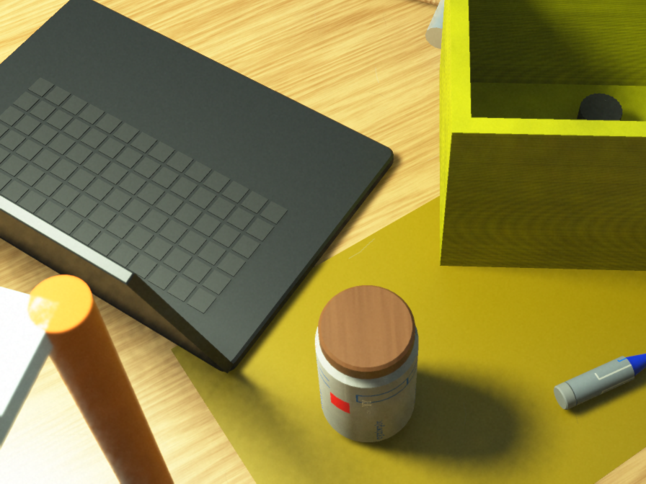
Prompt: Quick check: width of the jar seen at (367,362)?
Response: Roughly 64 mm.

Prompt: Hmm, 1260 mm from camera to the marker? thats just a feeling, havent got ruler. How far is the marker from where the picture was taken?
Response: Roughly 789 mm.

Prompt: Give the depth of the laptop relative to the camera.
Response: Roughly 898 mm.

